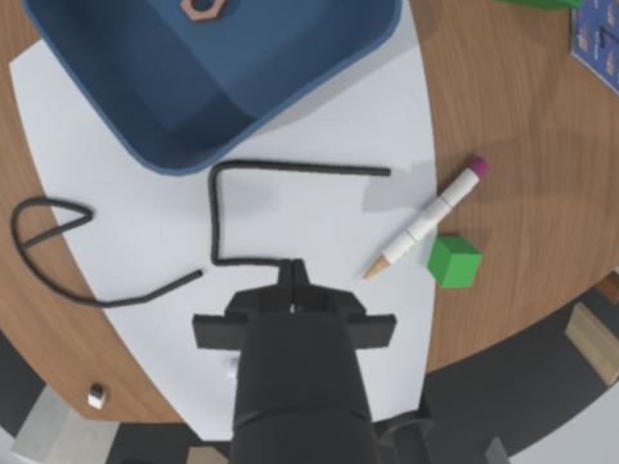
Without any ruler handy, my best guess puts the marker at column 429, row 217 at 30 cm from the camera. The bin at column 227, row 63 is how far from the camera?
17.2 cm.
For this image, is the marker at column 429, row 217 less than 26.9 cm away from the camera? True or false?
True.
